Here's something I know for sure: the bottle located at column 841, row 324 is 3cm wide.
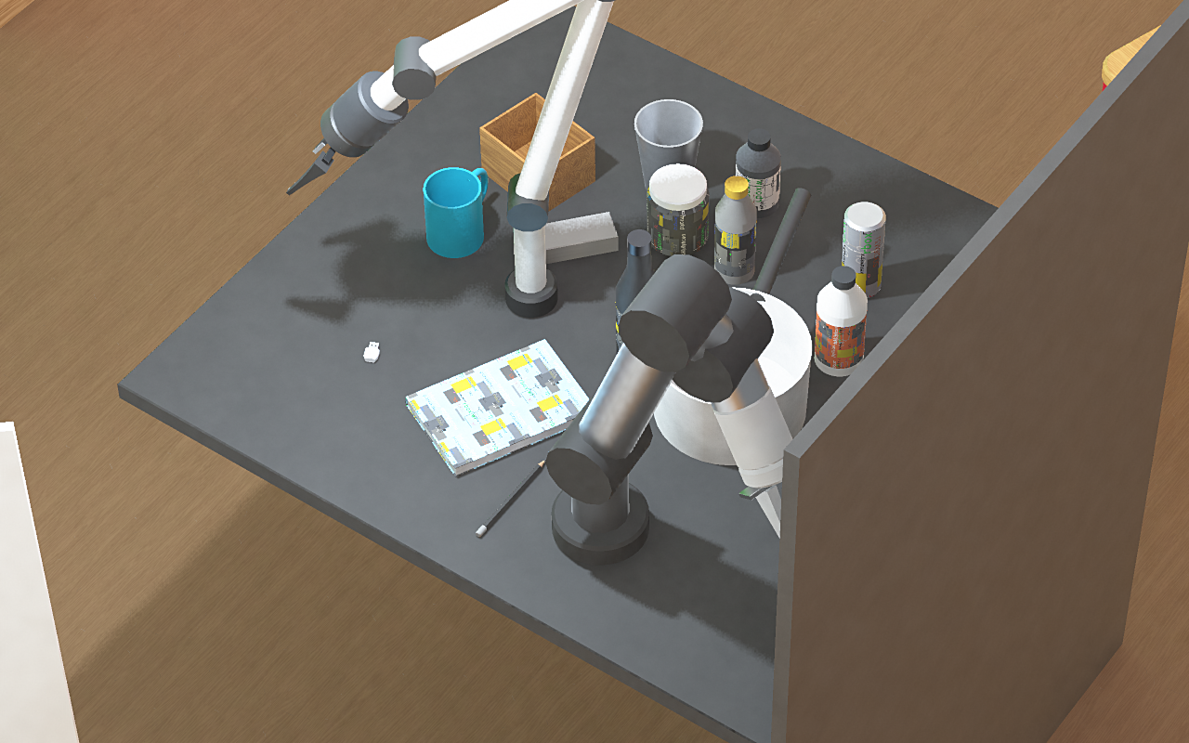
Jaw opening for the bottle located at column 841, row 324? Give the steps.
Actual size = 3.0 cm (your figure)
So the width is 3.0 cm.
